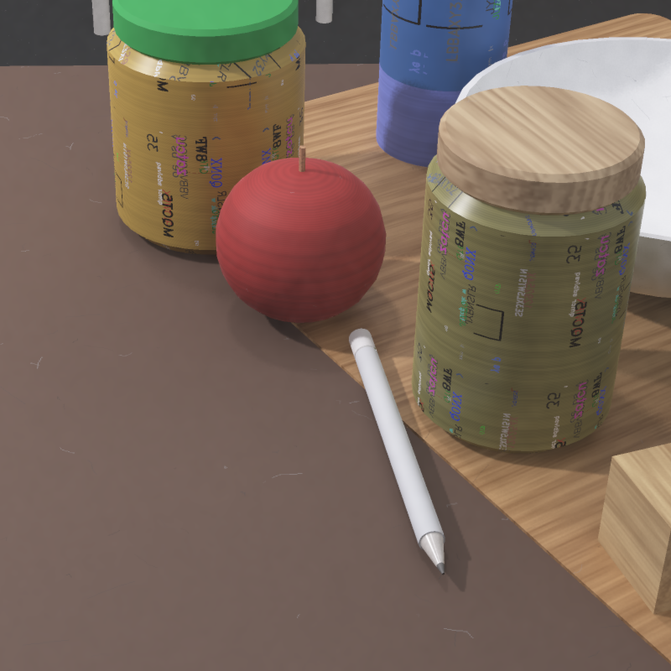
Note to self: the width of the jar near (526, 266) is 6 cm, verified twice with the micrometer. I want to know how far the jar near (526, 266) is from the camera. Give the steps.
True size: about 6.0 cm (as stated)
Edge pixels: (421, 262), (631, 277)
Apparent size = sqrt((631 - 421)^2 + (277 - 262)^2) = 211 px
Focal length: about 1510 px
Distance from the camera = focal length * true size / apparent size = 1510 * 6.0 / 211 = 42.9 cm
